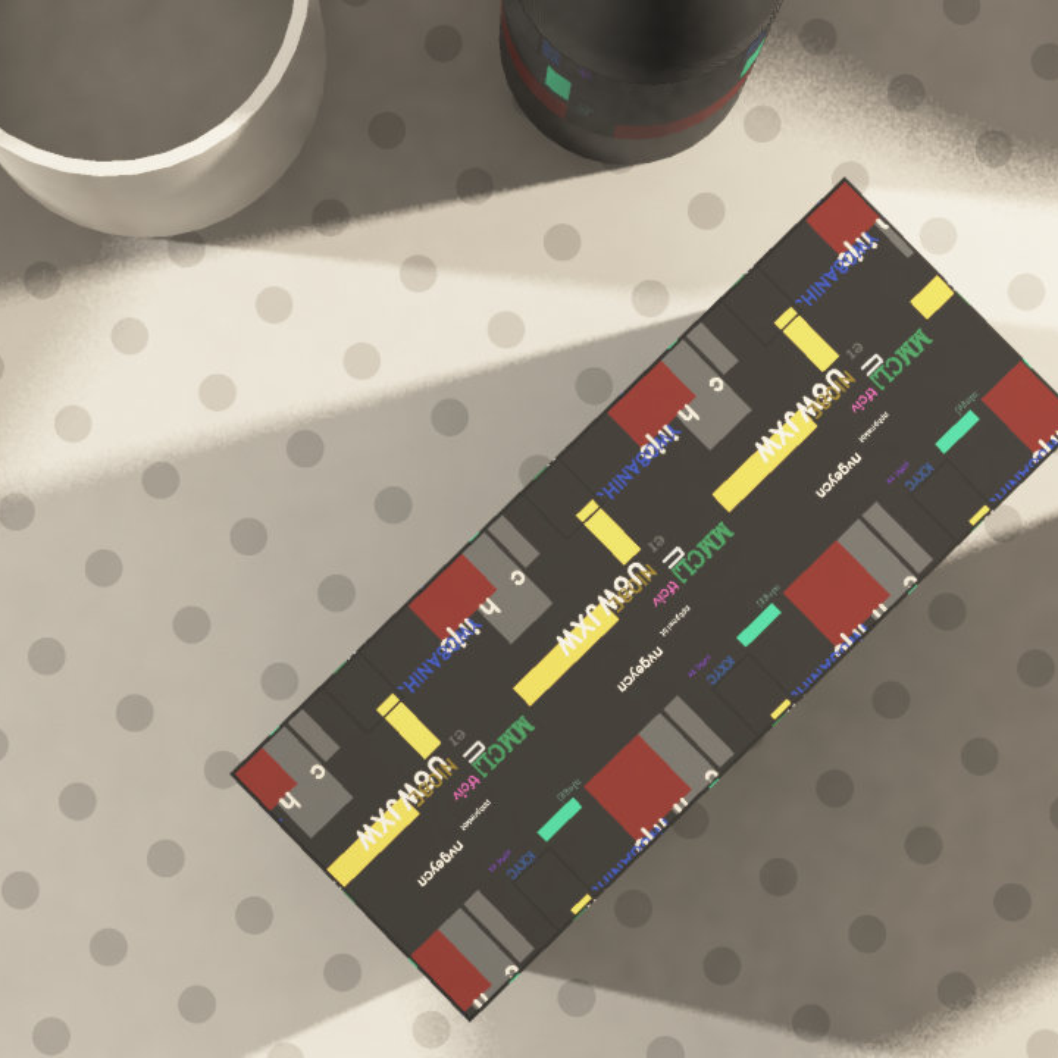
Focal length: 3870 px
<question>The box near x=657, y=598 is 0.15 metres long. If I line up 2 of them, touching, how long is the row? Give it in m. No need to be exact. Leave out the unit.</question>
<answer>0.3</answer>
